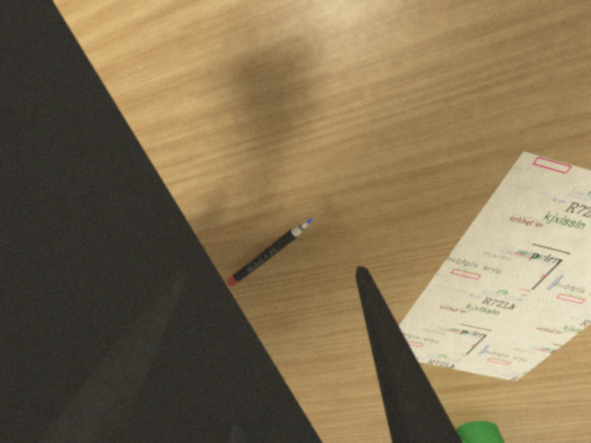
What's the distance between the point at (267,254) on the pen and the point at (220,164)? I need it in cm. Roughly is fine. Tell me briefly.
They're about 10cm apart.
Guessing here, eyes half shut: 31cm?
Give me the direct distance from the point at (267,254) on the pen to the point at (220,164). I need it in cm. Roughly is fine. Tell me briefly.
Roughly 10cm in a straight line.
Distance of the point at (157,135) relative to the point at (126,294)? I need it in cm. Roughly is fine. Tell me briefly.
About 171cm, straight-line.
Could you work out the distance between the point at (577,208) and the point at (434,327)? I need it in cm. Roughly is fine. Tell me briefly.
Estimated: 19cm.
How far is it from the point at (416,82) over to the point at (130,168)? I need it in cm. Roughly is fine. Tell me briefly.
About 128cm.
